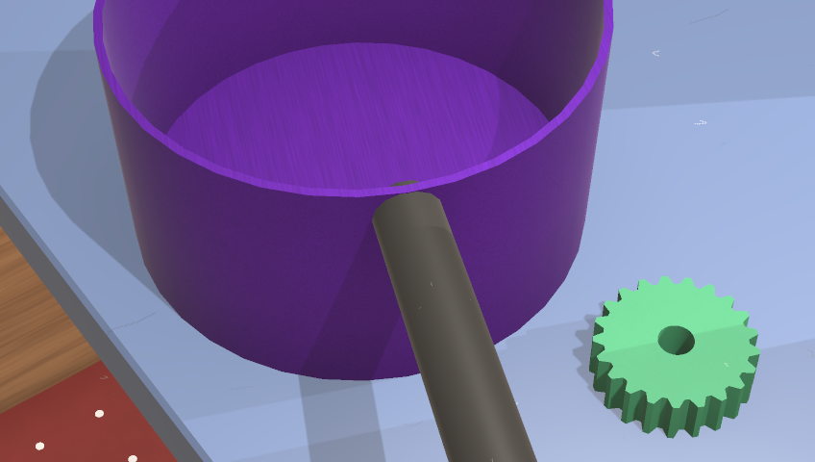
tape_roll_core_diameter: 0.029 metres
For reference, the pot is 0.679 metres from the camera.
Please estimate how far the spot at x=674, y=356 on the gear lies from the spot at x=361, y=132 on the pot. 0.157 metres.
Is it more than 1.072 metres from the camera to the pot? No.
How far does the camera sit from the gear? 0.593 metres.
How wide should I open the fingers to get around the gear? 0.054 metres.
